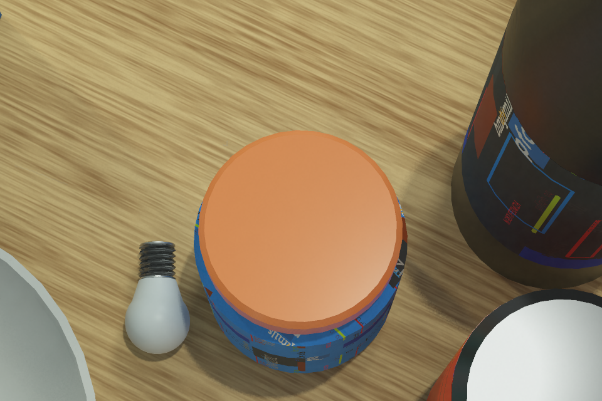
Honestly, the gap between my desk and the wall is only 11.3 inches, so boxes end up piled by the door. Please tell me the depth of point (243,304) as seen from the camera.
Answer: 17.8 inches
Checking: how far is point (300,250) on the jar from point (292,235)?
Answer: 0.2 inches
